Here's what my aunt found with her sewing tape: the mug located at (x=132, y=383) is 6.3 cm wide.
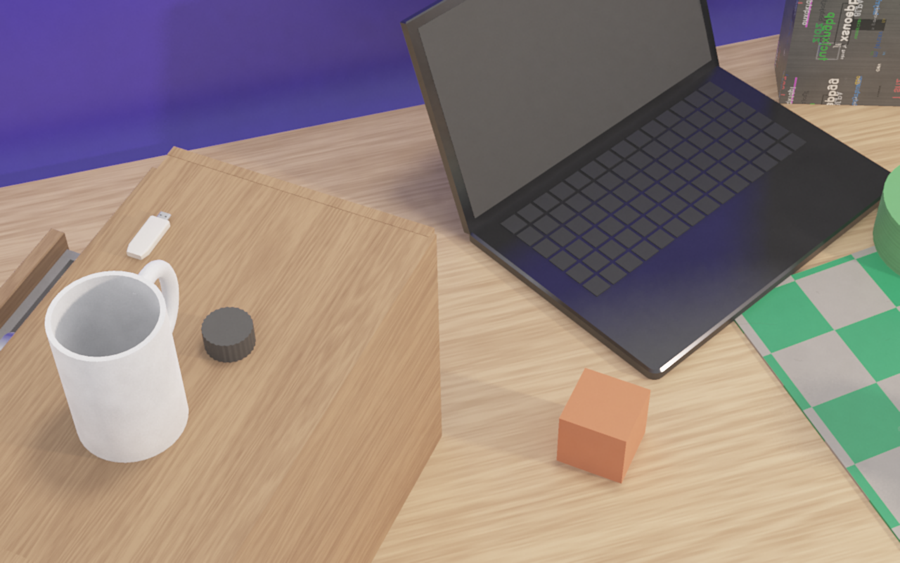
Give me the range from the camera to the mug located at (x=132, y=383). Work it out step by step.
Actual span ≈ 6.3 cm (from the question)
Edges: (61, 379), (176, 354)
Apparent span = √((176 − 61)² + (379 − 354)²) = 118 px
Focal length ≈ 1580 px
Distance = focal length × actual span ÷ apparent span = 1580 × 6.3 ÷ 118 = 84.4 cm
